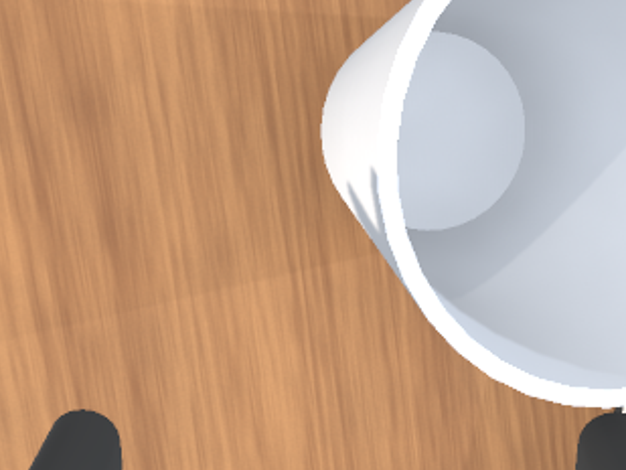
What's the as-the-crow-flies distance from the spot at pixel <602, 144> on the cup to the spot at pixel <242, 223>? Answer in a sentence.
They're about 9 cm apart.
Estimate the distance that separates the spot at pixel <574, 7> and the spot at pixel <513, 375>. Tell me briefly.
Around 8.7 cm, point to point.
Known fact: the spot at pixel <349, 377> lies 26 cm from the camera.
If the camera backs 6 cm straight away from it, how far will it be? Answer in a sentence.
That comes to 32 cm.
